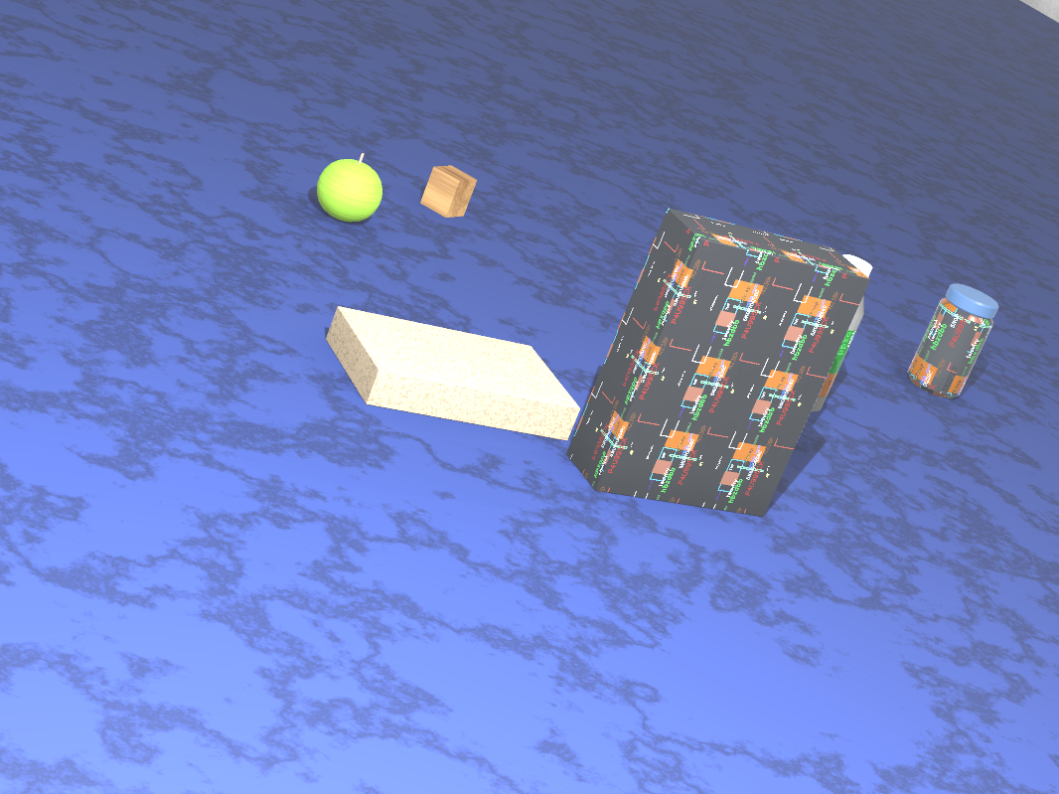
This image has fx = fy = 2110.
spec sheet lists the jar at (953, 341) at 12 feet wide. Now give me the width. I think there's been a mix-up: it looks like 0.2 feet, not 12 feet.
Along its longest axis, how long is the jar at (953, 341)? 0.4 feet
